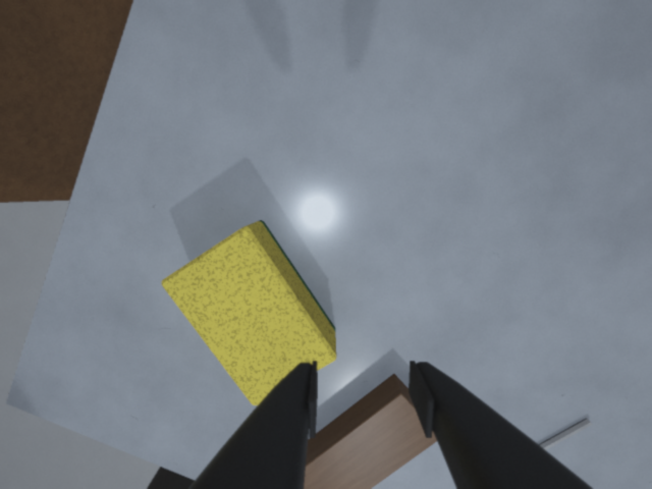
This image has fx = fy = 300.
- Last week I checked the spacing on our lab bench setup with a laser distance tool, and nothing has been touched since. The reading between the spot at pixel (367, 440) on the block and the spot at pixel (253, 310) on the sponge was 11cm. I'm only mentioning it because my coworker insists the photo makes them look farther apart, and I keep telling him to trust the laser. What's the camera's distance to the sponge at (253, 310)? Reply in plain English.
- The sponge at (253, 310) sits 15cm from the camera.
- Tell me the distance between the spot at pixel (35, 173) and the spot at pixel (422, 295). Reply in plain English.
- Measured point to point, the spot at pixel (35, 173) and the spot at pixel (422, 295) are 64cm apart.
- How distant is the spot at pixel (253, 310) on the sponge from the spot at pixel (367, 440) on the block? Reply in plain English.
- In the real scene, the spot at pixel (367, 440) on the block and the spot at pixel (253, 310) on the sponge are separated by 11cm, point to point.
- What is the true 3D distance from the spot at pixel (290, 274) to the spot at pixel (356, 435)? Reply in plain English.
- The direct distance between the spot at pixel (290, 274) and the spot at pixel (356, 435) works out to 11cm.
